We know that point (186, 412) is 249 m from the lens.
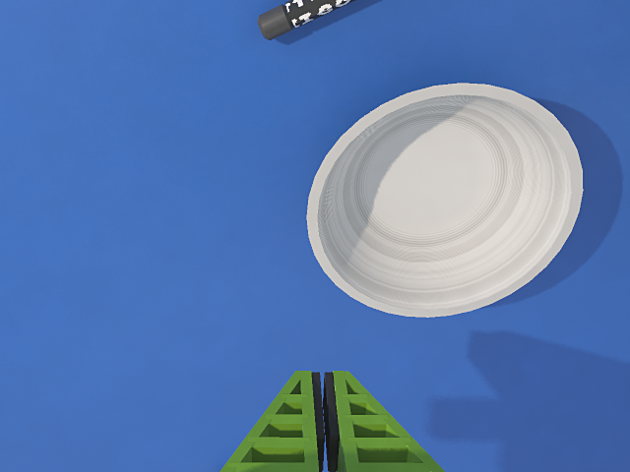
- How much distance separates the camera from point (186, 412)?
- I think there's been a mix-up: it looks like 249mm, not 249 m.
